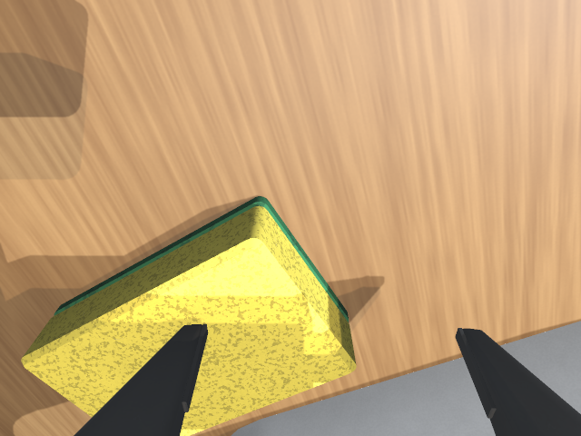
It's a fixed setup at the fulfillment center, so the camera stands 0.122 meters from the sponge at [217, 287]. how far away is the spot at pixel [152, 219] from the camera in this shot Roughly 0.144 meters.
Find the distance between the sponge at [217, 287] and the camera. 0.122 meters.
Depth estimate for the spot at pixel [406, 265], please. Roughly 0.154 meters.
